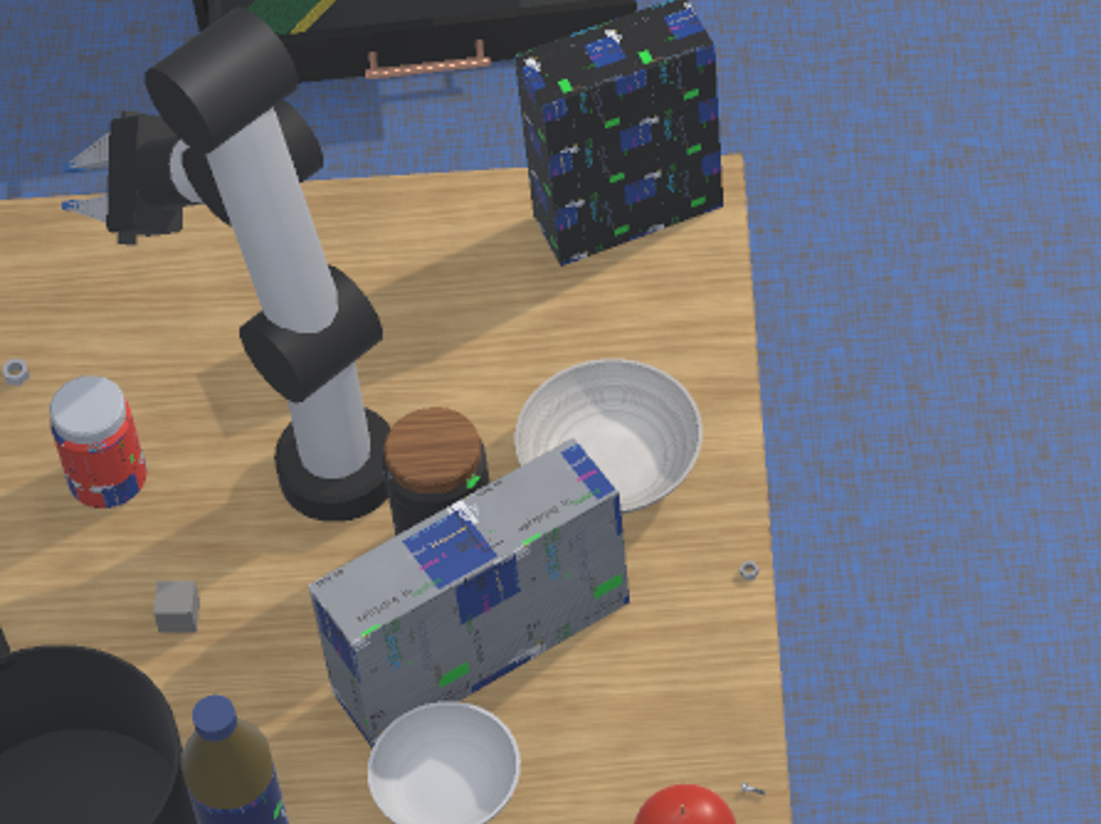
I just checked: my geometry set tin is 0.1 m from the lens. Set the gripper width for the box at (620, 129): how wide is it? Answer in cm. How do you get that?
Distance from the camera ≈ 303.0 cm
Opposite edges: (529, 163), (717, 96)
Size in the image = sqrt((717 - 529)^2 + (163 - 96)^2) = 200 px
Focal length ≈ 3730 px
Actual size = distance from the camera * size in the image / focal length = 303.0 * 200 / 3730 = 16.2 cm
